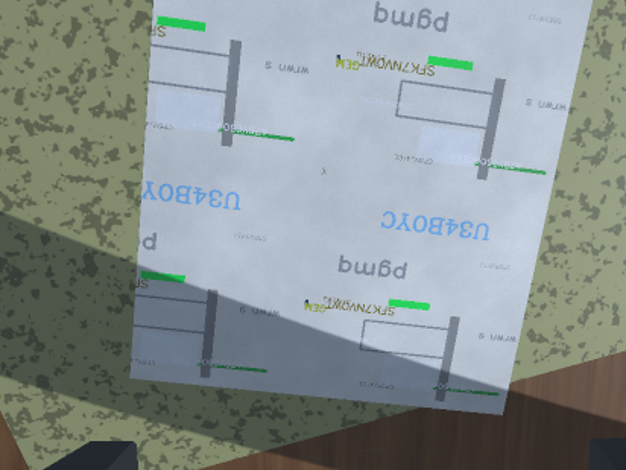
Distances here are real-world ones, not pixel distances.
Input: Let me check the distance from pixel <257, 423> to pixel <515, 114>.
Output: 0.224 m.
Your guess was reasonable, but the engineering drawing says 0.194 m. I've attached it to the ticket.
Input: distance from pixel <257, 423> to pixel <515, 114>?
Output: 0.194 m.
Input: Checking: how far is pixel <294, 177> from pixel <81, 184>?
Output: 0.093 m.
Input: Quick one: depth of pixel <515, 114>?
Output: 0.295 m.
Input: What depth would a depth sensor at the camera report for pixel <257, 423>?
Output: 0.354 m.
